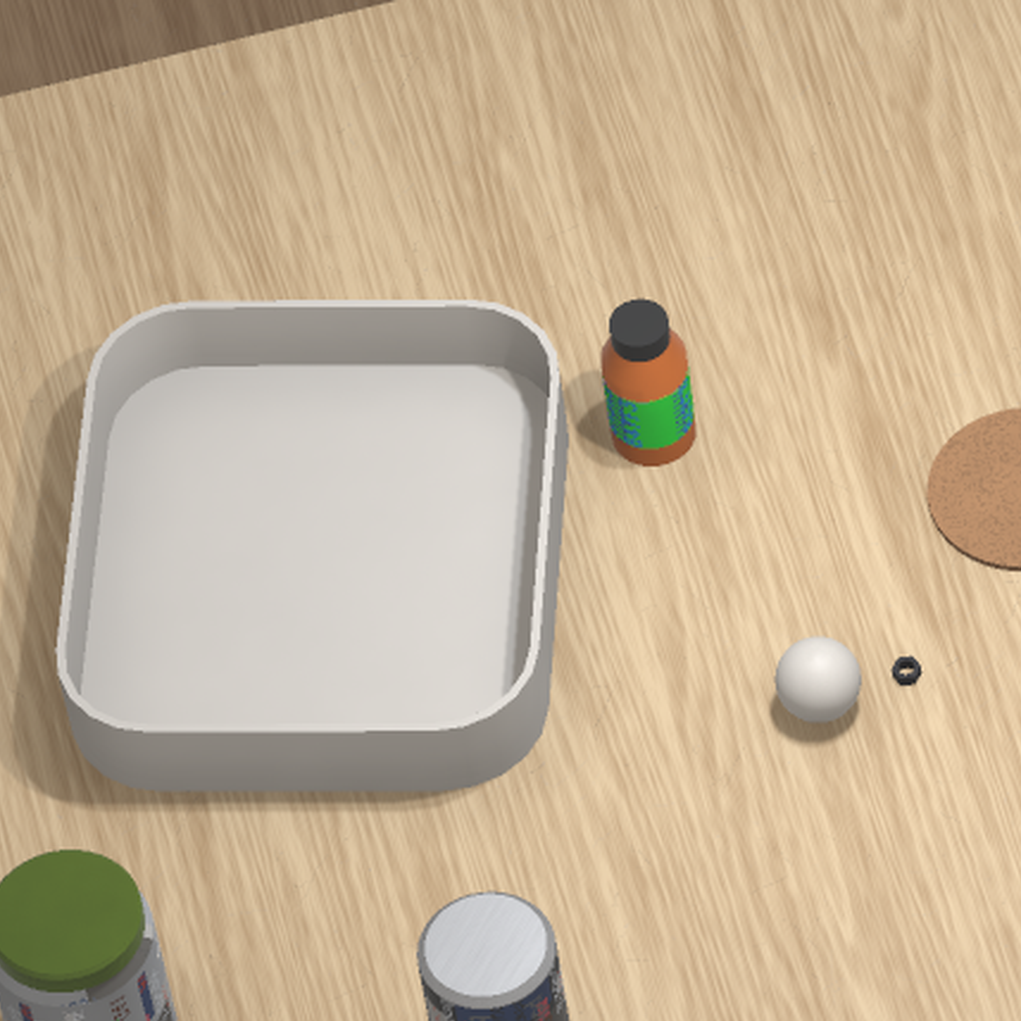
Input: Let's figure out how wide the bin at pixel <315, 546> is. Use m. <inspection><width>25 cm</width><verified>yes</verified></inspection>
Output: 0.25m
